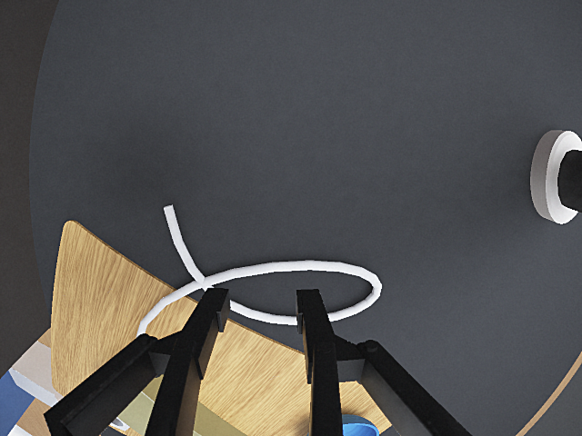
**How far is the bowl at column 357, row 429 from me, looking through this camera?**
9.6in.

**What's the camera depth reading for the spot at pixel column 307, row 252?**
7.6in.

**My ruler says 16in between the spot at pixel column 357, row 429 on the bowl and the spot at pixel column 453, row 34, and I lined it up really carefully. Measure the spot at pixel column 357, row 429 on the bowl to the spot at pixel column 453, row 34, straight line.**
16in.

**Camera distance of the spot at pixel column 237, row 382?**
9in.

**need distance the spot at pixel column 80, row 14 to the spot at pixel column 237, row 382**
14.4in.

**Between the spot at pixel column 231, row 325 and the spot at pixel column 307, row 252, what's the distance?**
3.5in.

